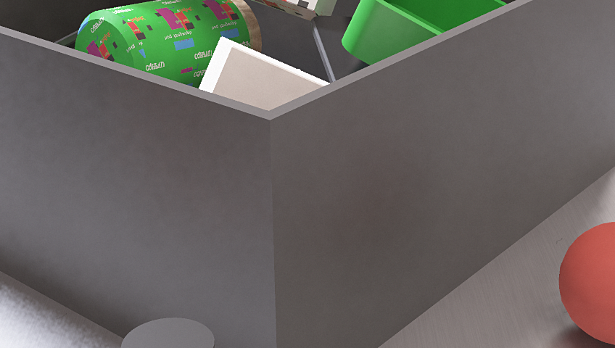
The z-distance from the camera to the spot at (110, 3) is 113.7 centimetres.
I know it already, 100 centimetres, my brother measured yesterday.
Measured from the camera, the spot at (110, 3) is 100 centimetres away.
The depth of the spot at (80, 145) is 49.8 centimetres.
